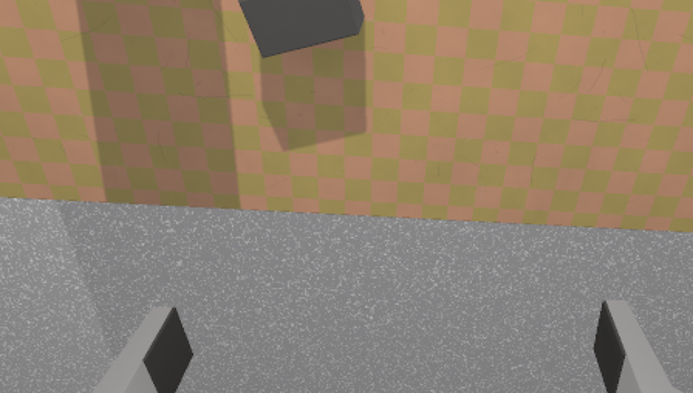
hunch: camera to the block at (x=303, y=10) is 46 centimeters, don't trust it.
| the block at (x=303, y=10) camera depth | 34 centimeters |
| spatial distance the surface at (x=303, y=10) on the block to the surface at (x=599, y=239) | 133 centimeters |
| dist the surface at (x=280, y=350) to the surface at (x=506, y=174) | 151 centimeters |
